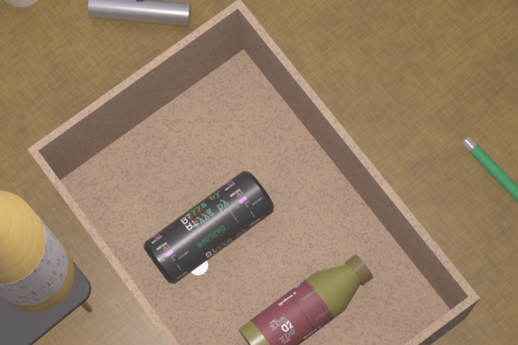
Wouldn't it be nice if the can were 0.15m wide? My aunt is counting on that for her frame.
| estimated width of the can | 0.05m |
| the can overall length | 0.13m |
